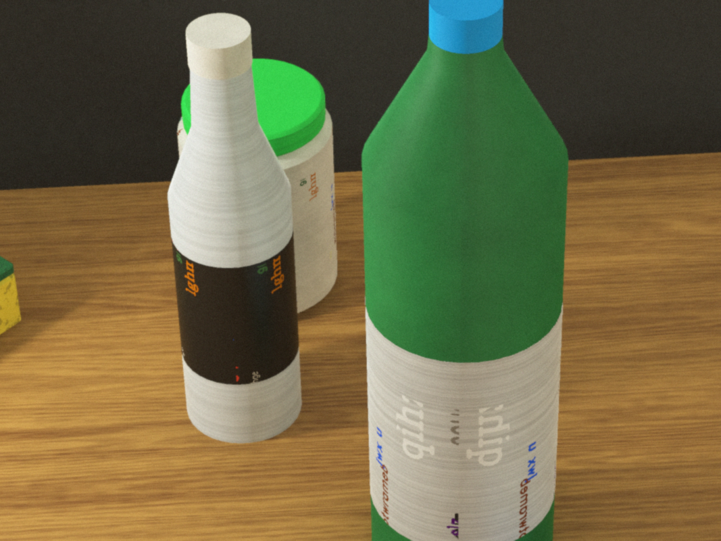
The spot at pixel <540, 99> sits 143.5 cm from the camera.
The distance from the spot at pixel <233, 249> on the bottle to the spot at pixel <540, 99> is 35.7 cm.
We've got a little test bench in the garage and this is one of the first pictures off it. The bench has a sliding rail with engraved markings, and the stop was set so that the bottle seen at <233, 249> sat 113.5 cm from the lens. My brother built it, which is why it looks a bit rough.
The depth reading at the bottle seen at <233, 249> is 113.5 cm.
